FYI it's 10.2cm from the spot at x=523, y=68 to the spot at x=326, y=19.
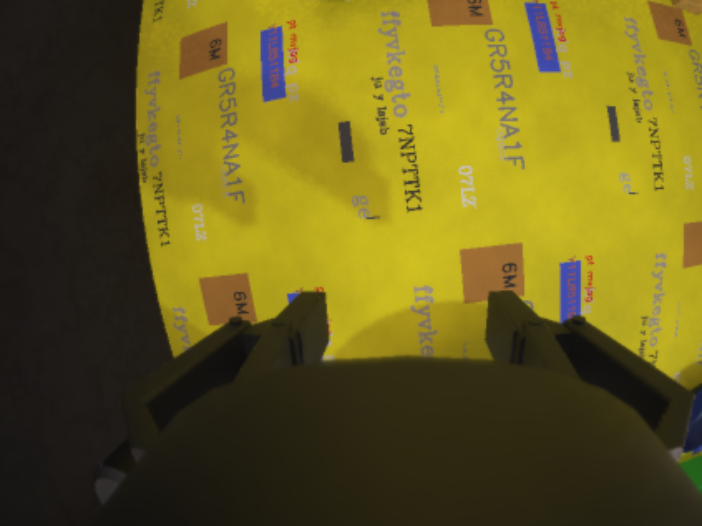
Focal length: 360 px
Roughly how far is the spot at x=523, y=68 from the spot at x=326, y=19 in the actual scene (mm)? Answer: 102 millimeters
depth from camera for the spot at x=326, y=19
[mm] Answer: 153 millimeters
